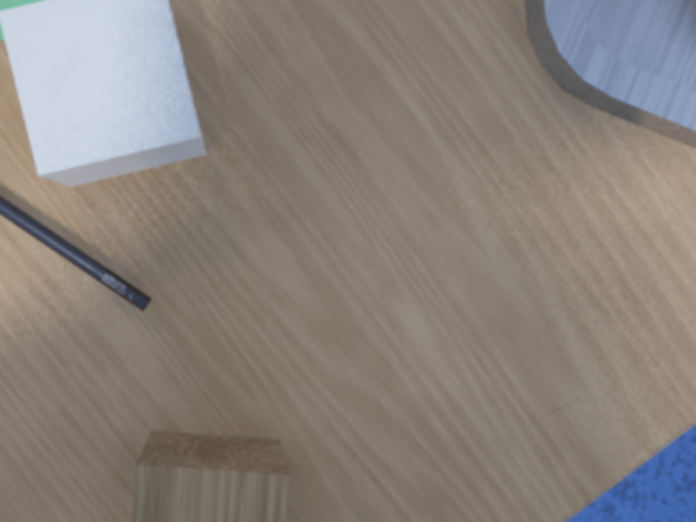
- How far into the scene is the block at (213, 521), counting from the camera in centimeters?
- 14 centimeters.
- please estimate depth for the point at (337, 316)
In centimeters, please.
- 16.8 centimeters.
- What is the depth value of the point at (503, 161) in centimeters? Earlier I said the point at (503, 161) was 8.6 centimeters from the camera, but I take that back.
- 17.2 centimeters.
